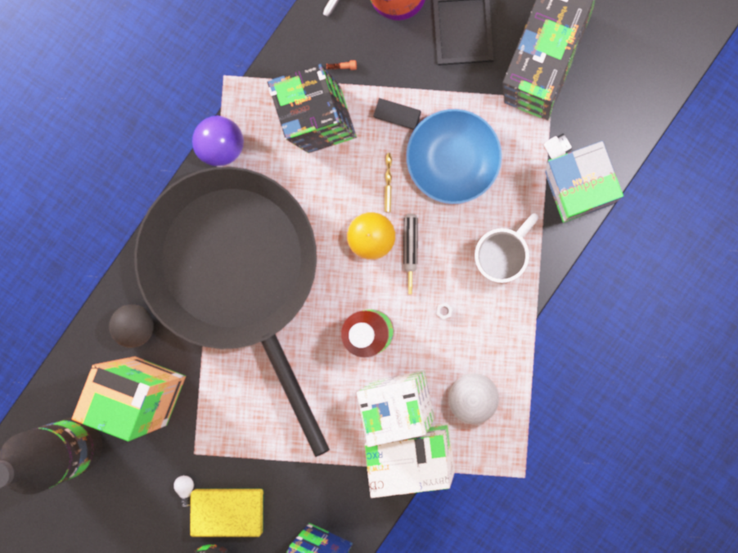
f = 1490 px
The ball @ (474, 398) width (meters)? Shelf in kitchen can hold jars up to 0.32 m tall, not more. 0.06 m.
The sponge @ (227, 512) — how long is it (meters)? 0.09 m.
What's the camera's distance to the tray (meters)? 2.01 m.
